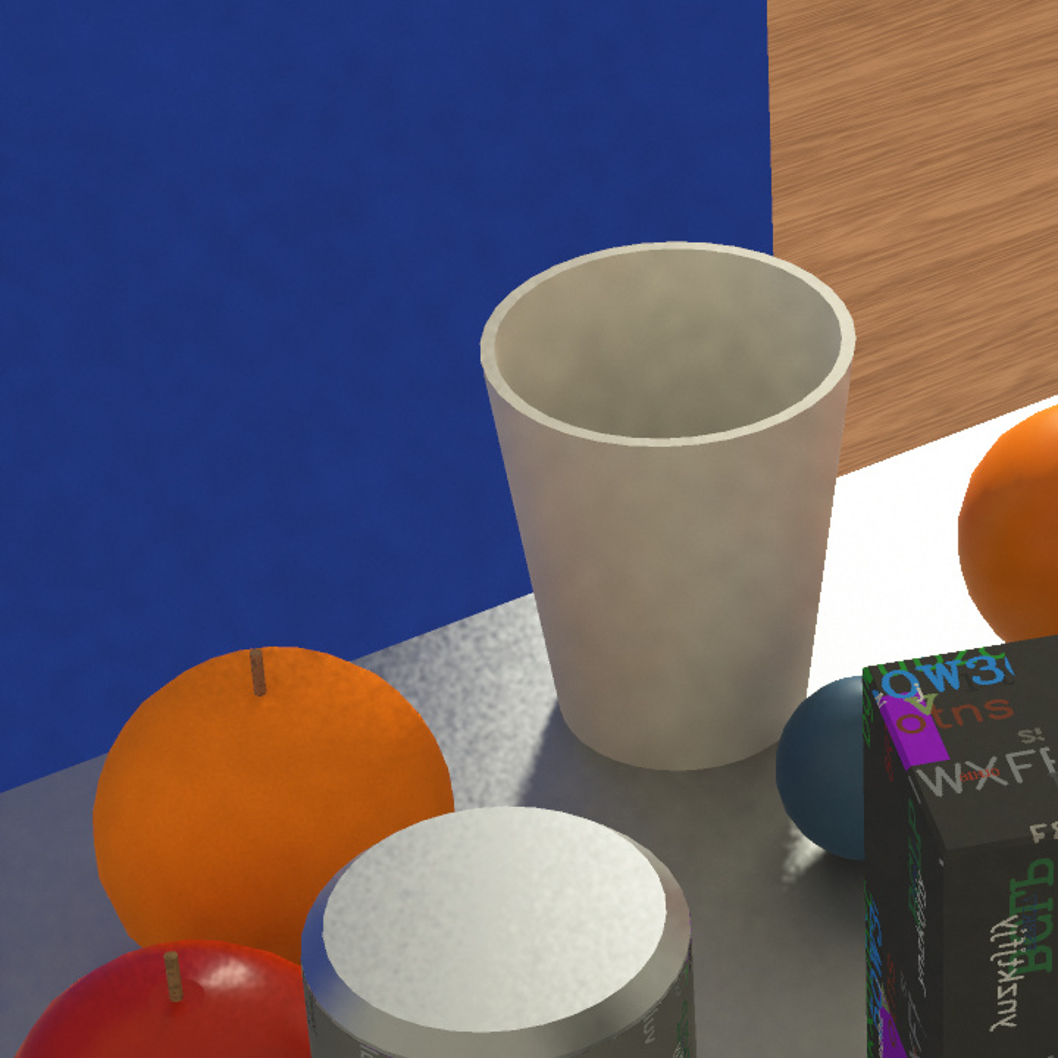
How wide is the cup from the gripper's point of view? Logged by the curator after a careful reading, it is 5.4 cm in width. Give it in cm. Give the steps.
True size = 5.4 cm (your figure)
So the width is 5.4 cm.
